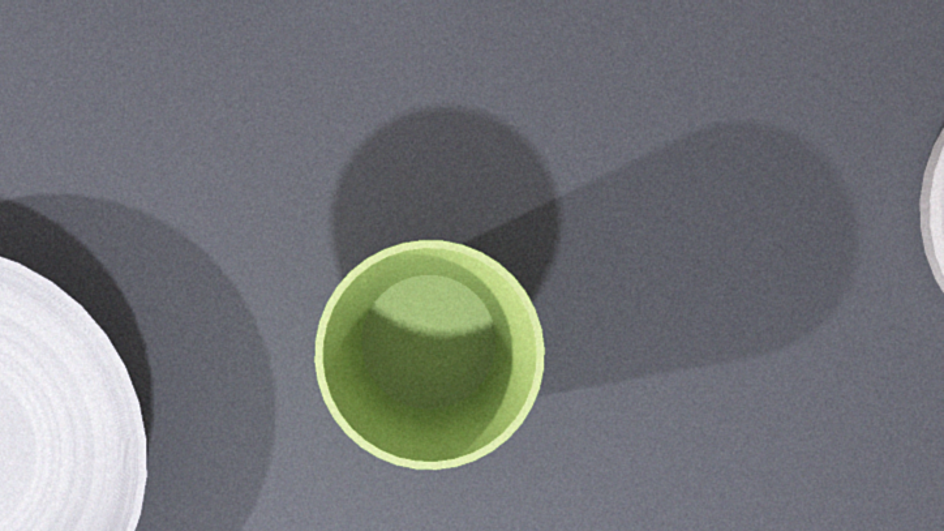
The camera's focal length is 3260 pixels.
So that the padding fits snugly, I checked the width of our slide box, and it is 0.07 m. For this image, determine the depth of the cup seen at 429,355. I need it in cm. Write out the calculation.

Actual size ≈ 9.0 cm
Edge pixels: (316, 354), (543, 354)
Size in pixels = 543 - 316 = 227 px
Distance from the camera = focal length × actual size / size in pixels = 3260 × 9.0 / 227 = 129.3 cm
